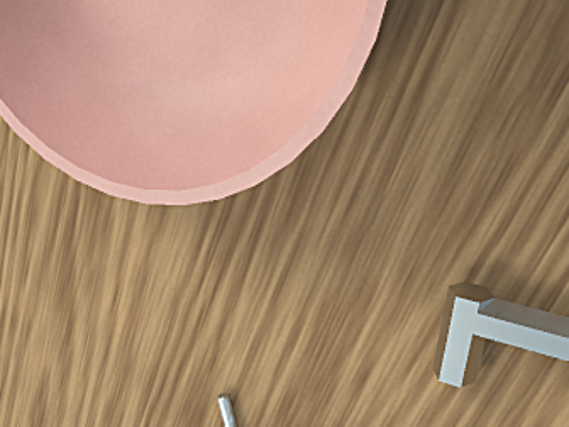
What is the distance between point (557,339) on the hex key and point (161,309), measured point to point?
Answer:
About 9.8 cm.
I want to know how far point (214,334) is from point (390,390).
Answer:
About 4.7 cm.
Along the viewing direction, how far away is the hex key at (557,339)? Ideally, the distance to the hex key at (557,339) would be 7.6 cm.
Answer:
That's 13.2 cm.
